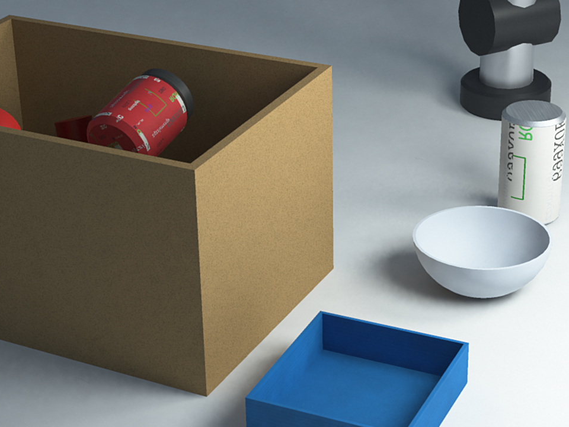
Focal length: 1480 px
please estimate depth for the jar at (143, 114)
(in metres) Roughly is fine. Around 1.4 m
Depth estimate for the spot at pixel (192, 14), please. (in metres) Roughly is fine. Around 2.2 m
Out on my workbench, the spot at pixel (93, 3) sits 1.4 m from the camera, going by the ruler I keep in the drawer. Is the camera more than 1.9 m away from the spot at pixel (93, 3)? No
